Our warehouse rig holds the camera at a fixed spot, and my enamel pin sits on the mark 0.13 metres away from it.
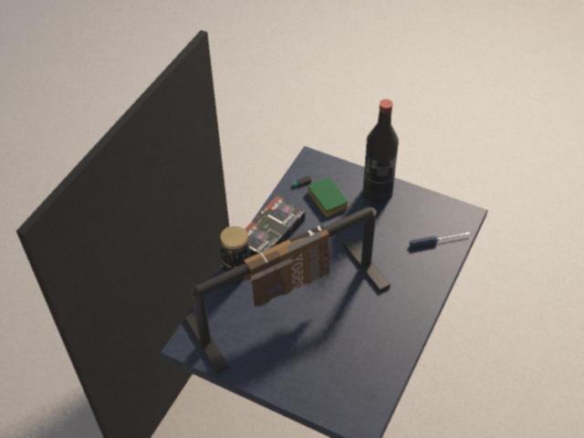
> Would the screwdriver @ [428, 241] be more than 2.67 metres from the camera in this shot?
No
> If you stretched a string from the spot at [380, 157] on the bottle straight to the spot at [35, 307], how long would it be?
It comes to 1.63 metres.
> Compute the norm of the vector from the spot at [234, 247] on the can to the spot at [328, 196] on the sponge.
They're about 0.33 metres apart.
